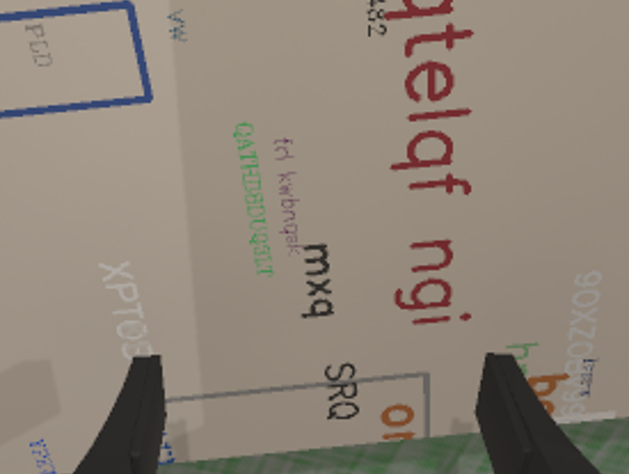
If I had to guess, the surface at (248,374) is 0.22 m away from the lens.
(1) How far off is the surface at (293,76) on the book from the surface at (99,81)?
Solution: about 0.04 m
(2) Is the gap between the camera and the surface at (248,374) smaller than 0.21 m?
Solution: yes
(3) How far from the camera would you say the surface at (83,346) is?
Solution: about 0.16 m
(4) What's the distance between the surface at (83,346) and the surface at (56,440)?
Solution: about 0.03 m
